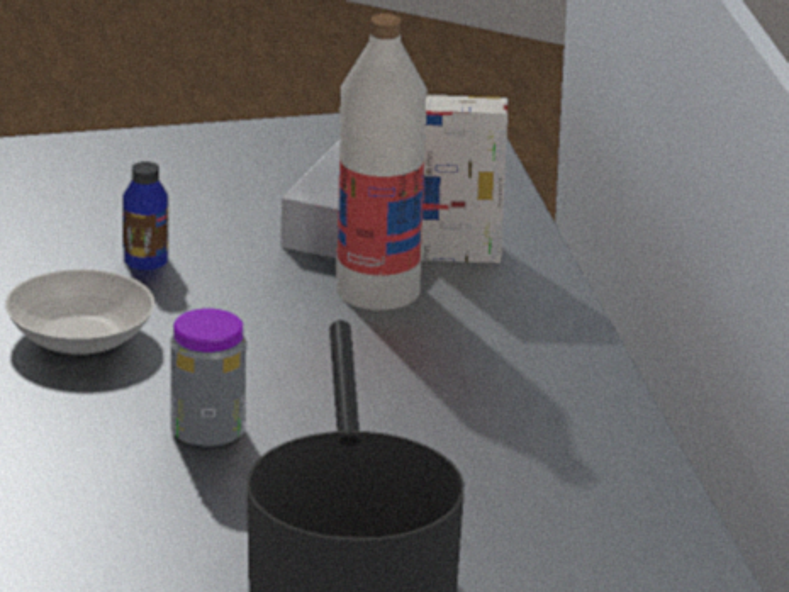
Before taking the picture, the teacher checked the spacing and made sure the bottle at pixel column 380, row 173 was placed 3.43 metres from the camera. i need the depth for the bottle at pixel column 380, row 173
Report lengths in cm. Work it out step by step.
Distance from the camera = 343.0 cm (your figure)
No estimate is needed, so the answer is 343.0 cm.
